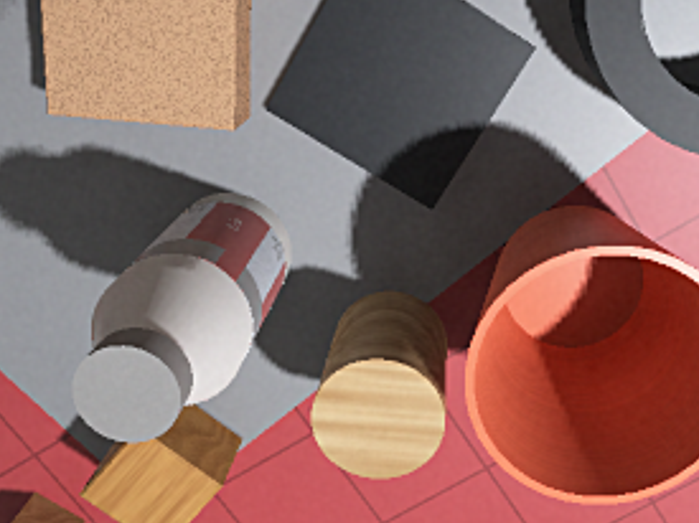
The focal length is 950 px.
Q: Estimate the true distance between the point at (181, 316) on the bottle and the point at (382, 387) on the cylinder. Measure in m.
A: ~0.08m
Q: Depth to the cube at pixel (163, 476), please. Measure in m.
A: ~0.39m
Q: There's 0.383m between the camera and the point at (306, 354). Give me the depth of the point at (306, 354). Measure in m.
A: 0.383m
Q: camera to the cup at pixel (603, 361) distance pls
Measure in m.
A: ~0.352m
